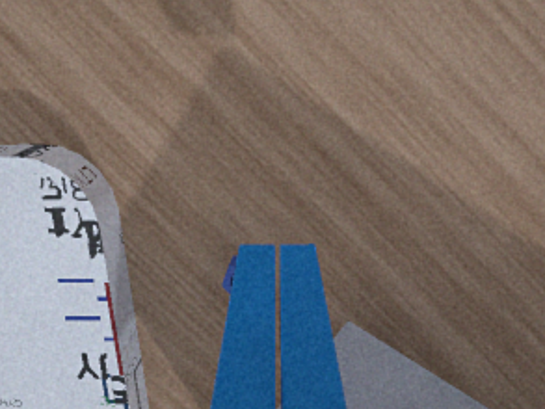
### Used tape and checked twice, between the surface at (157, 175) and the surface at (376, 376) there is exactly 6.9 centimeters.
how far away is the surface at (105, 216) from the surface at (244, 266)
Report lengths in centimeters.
5.5 centimeters

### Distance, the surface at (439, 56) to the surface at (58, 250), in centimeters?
10.5 centimeters

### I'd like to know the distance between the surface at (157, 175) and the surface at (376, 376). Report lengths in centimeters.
6.9 centimeters

